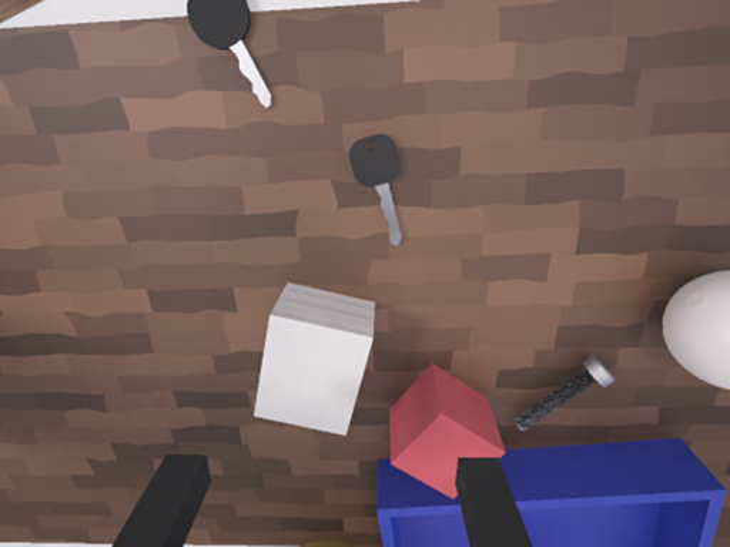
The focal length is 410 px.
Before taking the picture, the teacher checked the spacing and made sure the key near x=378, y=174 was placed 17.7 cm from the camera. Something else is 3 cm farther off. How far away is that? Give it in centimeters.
Going by the figure you gave, it's 20.7 cm.
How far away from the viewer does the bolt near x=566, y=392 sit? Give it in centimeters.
The camera is 20.8 cm from the bolt near x=566, y=392.
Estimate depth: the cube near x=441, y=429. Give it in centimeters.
Depth: 18.5 cm.
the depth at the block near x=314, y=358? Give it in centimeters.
The depth is 17.8 cm.
